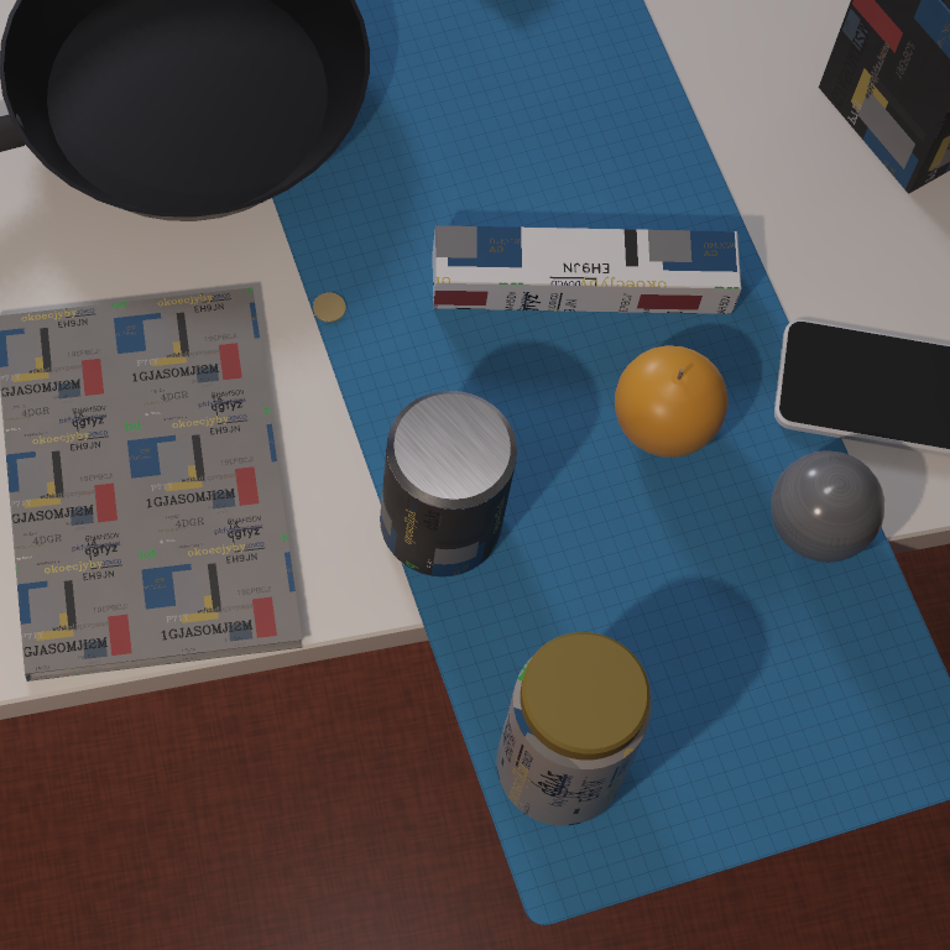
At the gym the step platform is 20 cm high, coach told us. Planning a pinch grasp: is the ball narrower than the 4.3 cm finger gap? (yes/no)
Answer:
No.
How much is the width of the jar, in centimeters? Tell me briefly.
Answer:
Somewhere near 7.1 cm.
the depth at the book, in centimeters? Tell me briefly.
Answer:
138 cm, roughly.
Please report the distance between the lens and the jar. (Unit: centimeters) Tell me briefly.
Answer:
119.1 cm or so.
